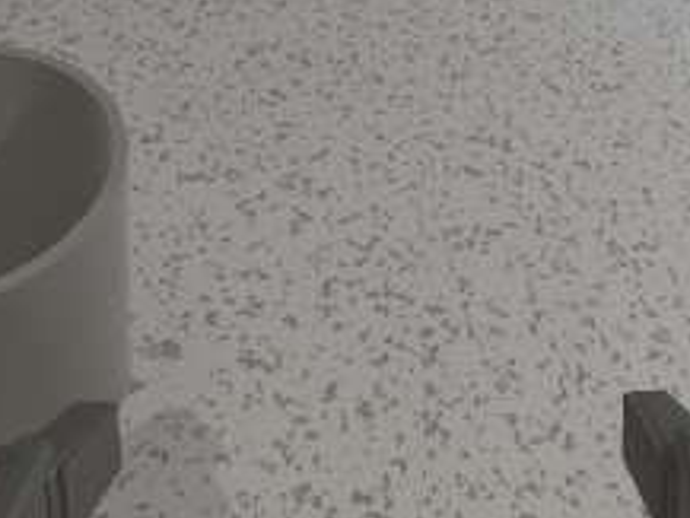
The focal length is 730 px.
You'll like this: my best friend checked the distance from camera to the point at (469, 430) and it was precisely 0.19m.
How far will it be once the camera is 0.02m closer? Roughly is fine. 0.17m
